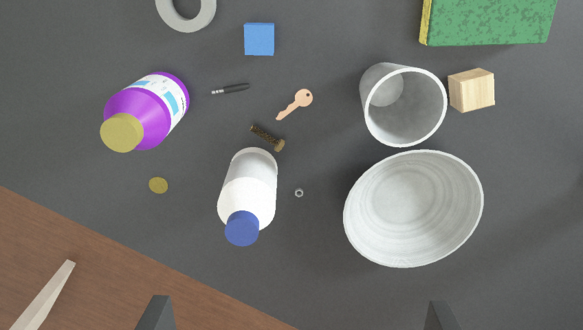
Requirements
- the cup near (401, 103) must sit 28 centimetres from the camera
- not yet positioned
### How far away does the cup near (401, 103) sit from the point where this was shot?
38.5 centimetres

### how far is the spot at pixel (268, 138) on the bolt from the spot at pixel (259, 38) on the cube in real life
11 centimetres

